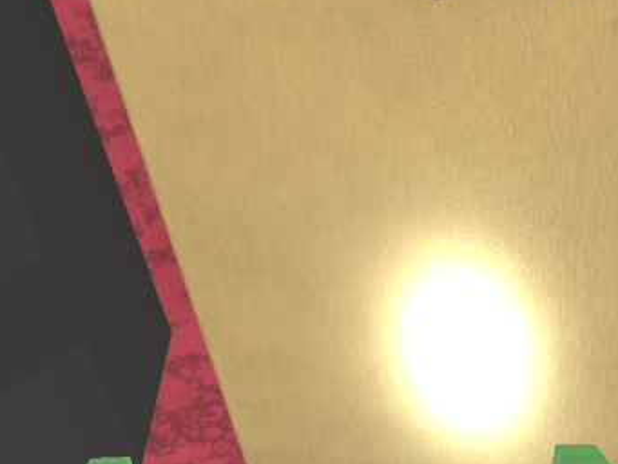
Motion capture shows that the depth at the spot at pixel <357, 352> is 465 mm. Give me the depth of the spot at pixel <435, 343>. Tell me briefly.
It's 462 mm away.
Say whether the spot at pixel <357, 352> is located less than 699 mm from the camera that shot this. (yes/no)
yes
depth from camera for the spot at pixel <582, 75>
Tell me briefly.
370 mm.
